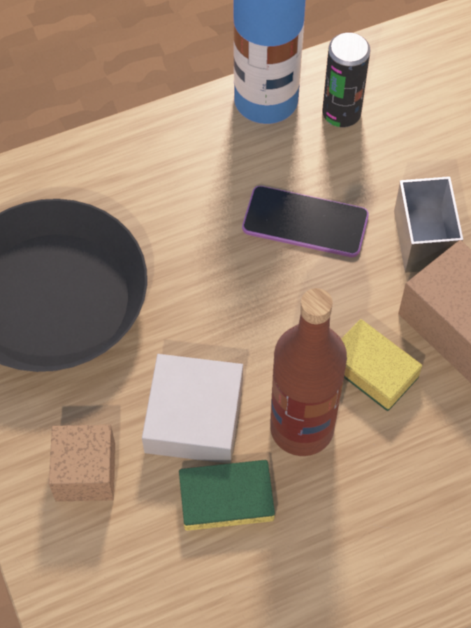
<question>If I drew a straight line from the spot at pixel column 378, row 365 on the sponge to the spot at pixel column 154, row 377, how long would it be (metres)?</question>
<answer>0.26 metres</answer>
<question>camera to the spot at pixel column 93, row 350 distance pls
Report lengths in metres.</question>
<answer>1.47 metres</answer>
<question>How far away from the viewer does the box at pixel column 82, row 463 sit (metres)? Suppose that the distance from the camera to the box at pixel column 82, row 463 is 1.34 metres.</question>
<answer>1.34 metres</answer>
